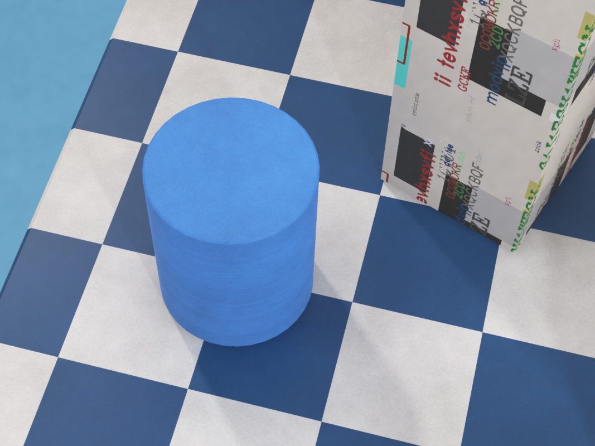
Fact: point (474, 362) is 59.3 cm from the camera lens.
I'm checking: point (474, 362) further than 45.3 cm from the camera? yes
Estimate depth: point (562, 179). 64.5 cm
